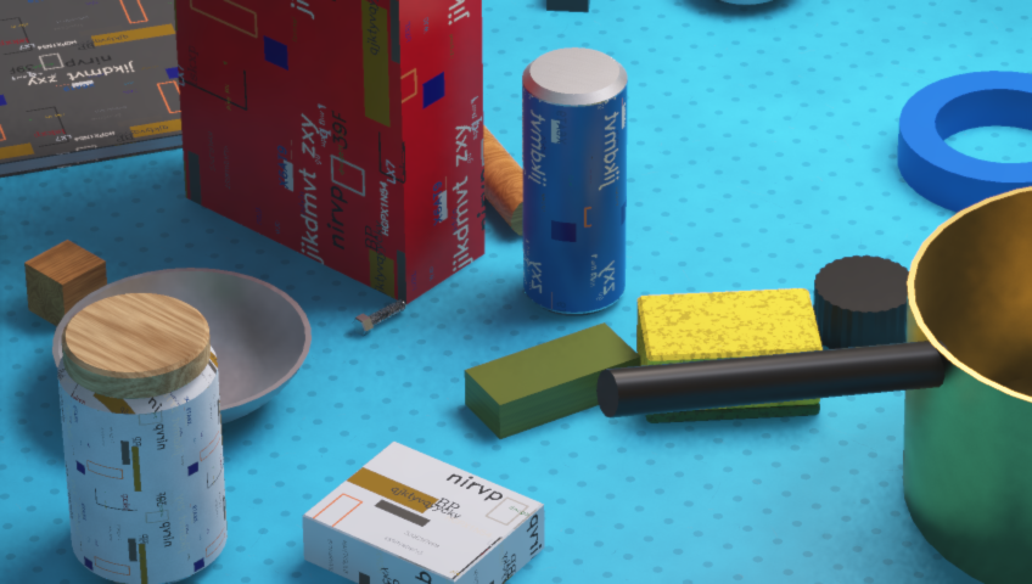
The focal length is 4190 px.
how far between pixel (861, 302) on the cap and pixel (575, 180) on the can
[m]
0.16m

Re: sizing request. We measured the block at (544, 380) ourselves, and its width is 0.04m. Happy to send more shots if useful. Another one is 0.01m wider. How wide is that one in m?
0.05m

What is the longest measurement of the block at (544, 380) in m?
0.09m

